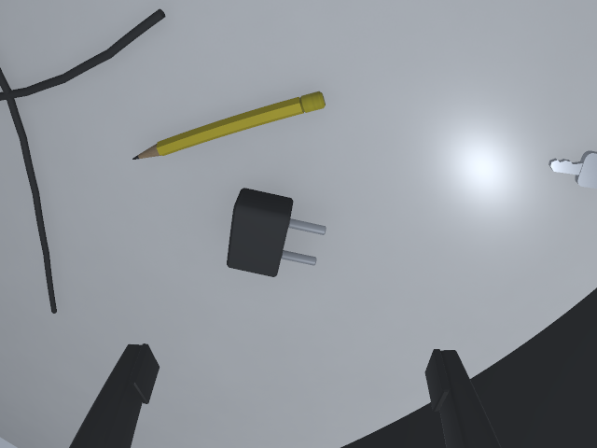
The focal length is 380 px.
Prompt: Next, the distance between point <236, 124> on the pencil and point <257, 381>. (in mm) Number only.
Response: 196

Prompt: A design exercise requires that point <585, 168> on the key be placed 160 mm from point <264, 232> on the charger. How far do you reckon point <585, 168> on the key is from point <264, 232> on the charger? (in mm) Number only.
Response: 161

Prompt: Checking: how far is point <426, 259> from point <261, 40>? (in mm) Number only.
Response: 135

